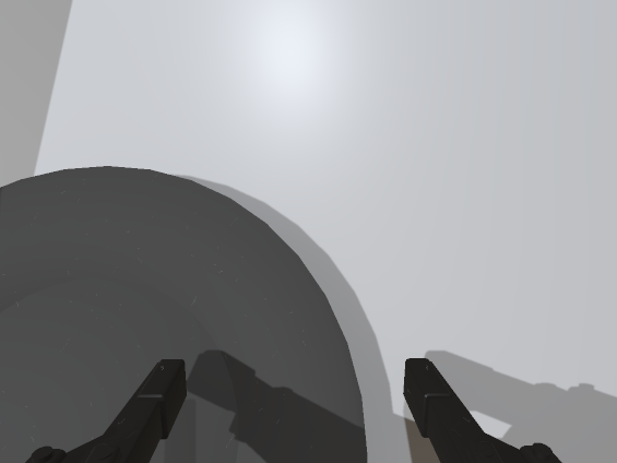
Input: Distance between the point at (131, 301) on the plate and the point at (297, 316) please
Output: 7.3cm.
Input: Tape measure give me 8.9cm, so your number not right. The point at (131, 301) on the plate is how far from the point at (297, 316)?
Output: 8.9cm.
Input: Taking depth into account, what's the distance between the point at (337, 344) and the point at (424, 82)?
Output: 16.9cm.
